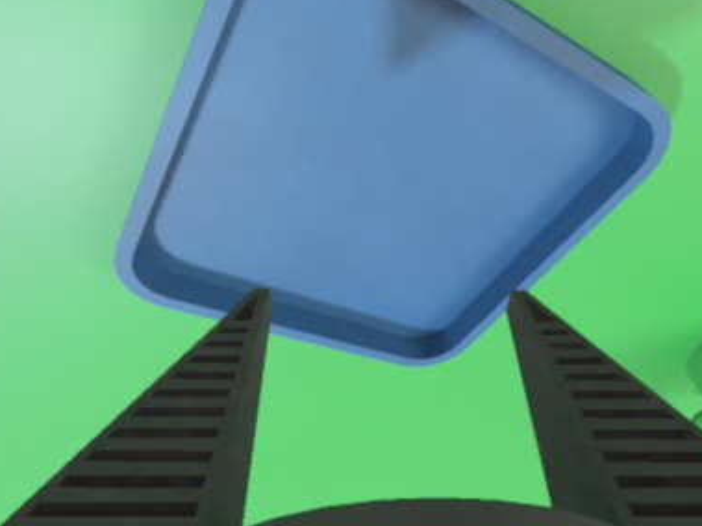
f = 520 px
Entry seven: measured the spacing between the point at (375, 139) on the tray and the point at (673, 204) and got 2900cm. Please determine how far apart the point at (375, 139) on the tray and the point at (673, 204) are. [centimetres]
That 2900cm doesn't fit this picture. I'd estimate 14.8cm.

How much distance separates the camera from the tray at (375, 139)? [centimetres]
19.2cm

